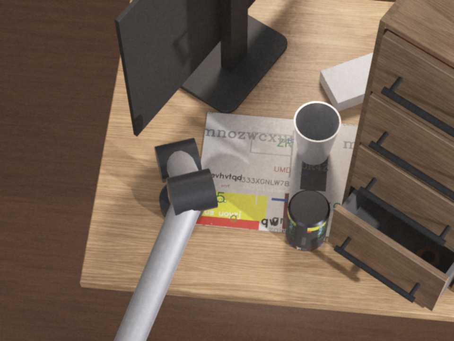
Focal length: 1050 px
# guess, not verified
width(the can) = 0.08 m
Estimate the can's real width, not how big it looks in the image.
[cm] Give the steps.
Depth ~ 183.5 cm
Endpoints: (287, 217), (327, 223)
Apparent span = sqrt((327 - 287)**2 + (223 - 217)**2) = 40 px
Actual span = depth * apparent span / focal length = 183.5 * 40 / 1050 = 7.0 cm
